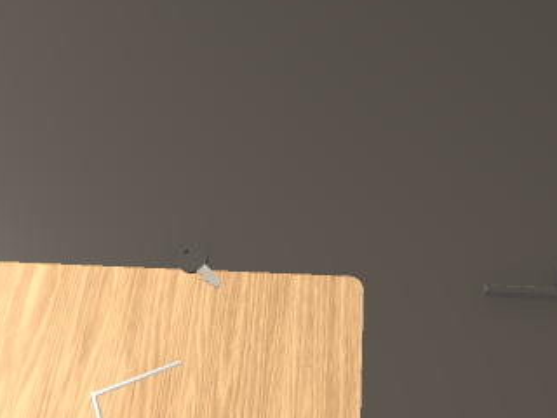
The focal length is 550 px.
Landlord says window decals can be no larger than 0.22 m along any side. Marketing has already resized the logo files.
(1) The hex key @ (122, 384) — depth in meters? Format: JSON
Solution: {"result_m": 0.378}
